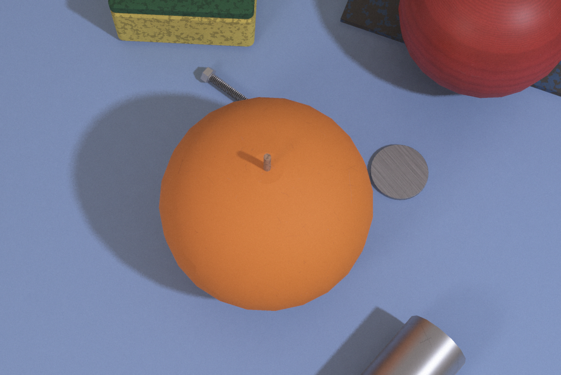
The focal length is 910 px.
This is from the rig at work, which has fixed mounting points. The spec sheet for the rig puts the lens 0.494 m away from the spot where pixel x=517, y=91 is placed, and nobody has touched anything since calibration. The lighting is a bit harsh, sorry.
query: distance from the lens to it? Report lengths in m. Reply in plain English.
0.494 m from the camera.
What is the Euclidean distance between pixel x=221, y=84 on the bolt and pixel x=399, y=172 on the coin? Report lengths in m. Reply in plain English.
It comes to 0.114 m.
